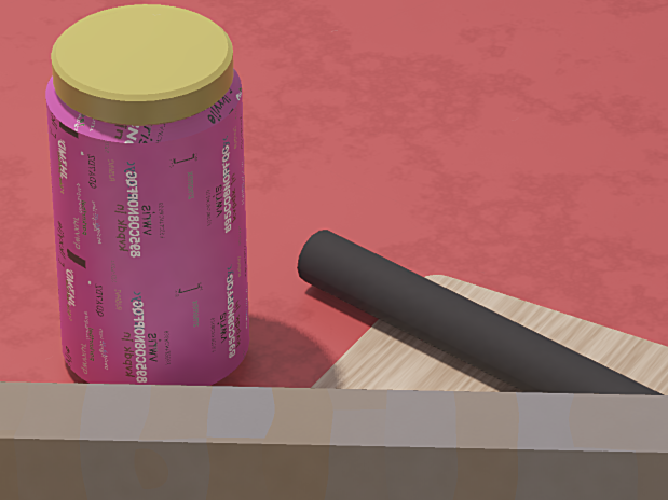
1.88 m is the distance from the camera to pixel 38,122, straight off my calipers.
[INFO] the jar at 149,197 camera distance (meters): 1.63
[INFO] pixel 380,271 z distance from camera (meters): 1.73
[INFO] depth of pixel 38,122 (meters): 1.88
